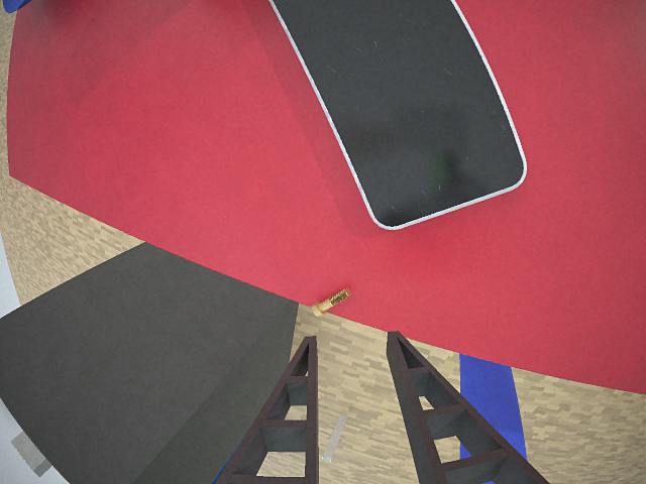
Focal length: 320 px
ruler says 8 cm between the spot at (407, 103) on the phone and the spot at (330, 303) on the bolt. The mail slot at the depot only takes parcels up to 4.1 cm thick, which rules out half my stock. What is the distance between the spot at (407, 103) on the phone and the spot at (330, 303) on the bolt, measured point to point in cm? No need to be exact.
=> 8 cm
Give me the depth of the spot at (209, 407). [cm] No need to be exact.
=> 56 cm
